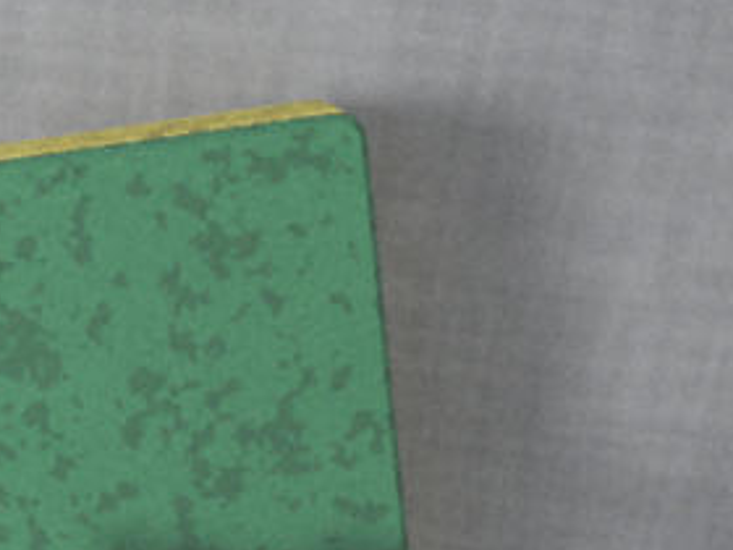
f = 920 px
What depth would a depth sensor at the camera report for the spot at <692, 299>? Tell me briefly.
Close to 17.4 centimetres.
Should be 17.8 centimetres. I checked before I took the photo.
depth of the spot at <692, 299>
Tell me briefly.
17.8 centimetres, as you mentioned.
